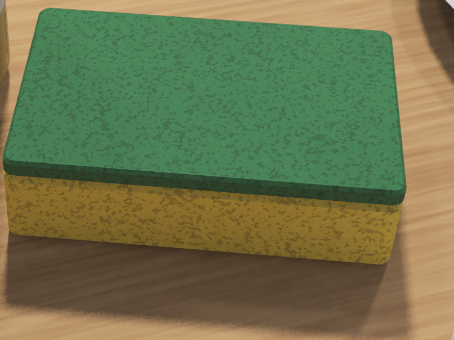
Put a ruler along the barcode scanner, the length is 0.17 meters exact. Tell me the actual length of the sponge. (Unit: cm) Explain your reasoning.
Depth ~ 34.8 cm
Opposite edges: (12, 117), (402, 149)
Apparent size = sqrt((402 - 12)**2 + (149 - 117)**2) = 391 px
Focal length ~ 1200 px
Real size = depth * apparent size / focal length = 34.8 * 391 / 1200 = 11.3 cm
